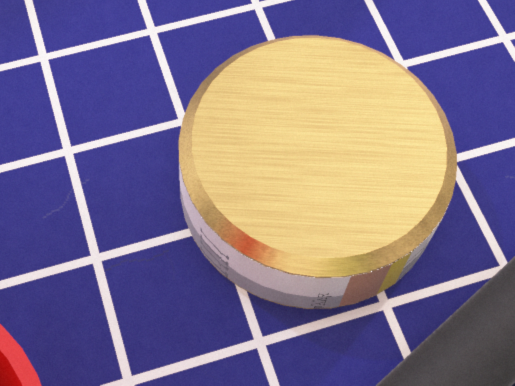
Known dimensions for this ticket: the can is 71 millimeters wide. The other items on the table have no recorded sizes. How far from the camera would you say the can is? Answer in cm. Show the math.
Real size ≈ 7.1 cm (your figure)
Edges: (179, 172), (456, 172)
Size in pixels = 456 − 179 = 277 px
Focal length ≈ 870 px
Depth = focal length × real size / size in pixels = 870 × 7.1 / 277 = 22.3 cm
